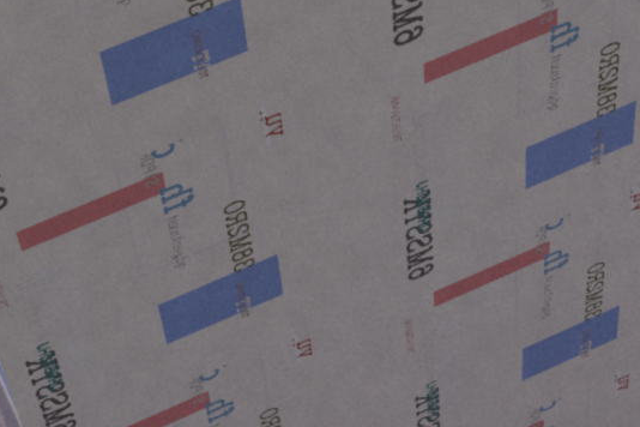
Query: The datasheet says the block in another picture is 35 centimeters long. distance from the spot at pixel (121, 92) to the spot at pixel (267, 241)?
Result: 4.4 centimeters
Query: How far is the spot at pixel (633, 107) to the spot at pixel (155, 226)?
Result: 7 centimeters
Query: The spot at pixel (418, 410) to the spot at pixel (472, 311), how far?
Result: 2.4 centimeters
